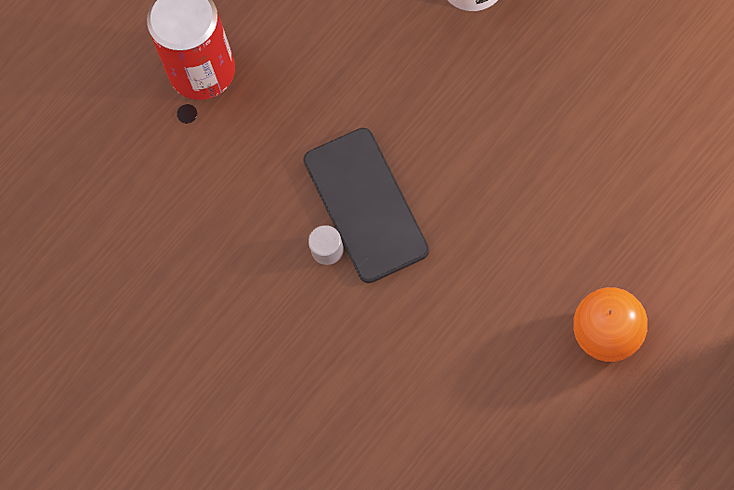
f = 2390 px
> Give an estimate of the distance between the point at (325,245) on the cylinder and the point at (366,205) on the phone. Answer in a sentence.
It's about 0.06 m.
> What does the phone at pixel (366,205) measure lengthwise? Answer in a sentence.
That's around 0.15 m.
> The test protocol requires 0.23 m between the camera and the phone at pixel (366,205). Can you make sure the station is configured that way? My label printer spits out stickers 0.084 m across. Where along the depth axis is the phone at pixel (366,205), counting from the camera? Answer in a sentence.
I'd say 2.29 m.
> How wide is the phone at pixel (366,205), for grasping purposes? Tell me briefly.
Around 0.07 m across.
